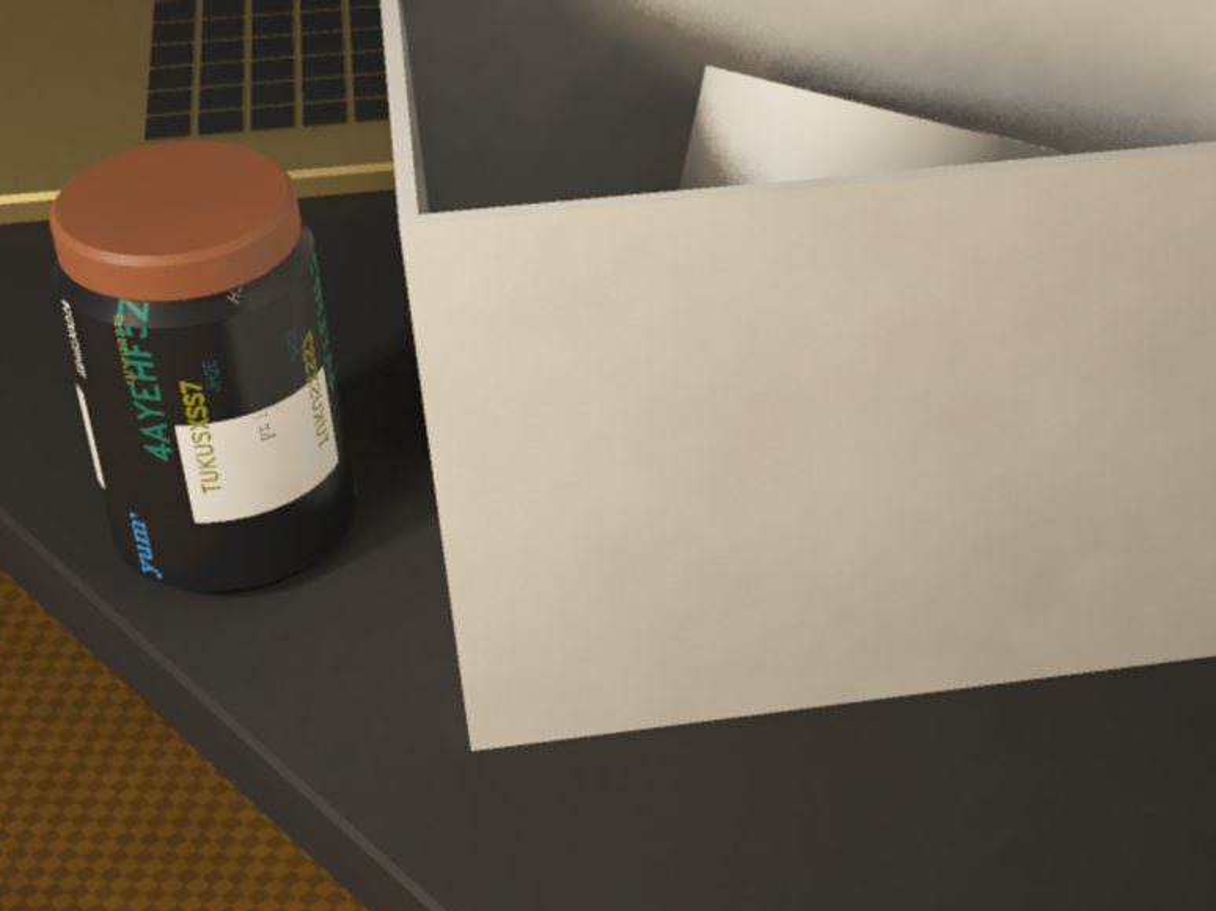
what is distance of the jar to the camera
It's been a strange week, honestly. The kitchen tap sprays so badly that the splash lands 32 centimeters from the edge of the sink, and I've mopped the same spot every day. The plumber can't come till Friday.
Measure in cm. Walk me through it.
True span ≈ 7.1 cm
Edges: (78, 396), (328, 338)
Apparent span = √((328 - 78)² + (396 - 338)²) = 257 px
Focal length ≈ 2670 px
Depth = focal length · true span / apparent span = 2670 · 7.1 / 257 = 73.8 cm
